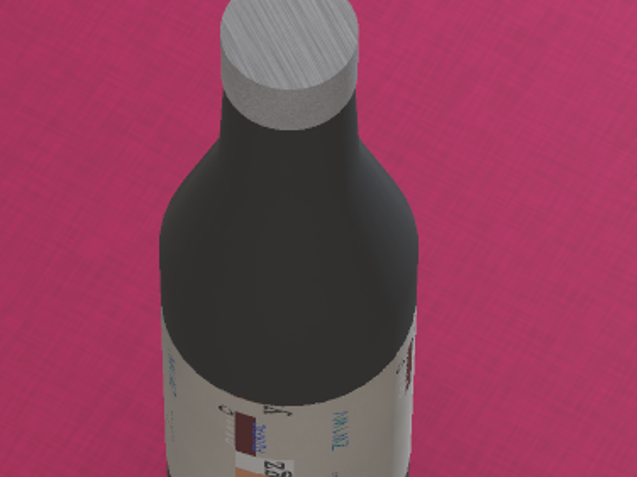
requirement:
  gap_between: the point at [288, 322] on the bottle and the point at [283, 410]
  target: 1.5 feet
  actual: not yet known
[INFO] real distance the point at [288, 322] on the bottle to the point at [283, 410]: 0.1 feet.
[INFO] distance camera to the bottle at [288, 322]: 4.2 feet.
